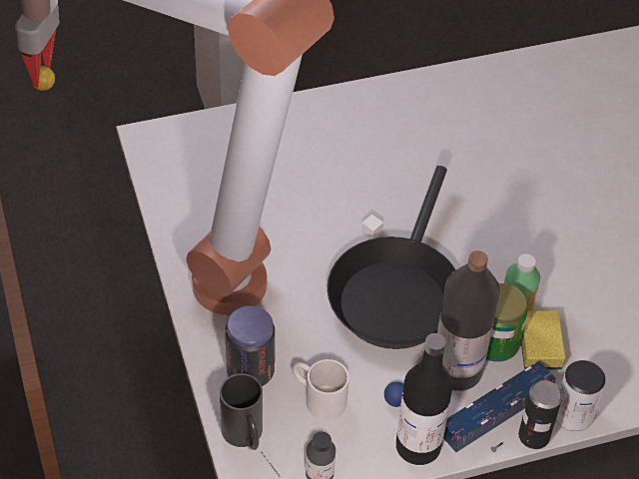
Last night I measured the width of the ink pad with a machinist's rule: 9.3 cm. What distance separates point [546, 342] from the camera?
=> about 247 cm
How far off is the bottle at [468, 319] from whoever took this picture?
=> about 228 cm
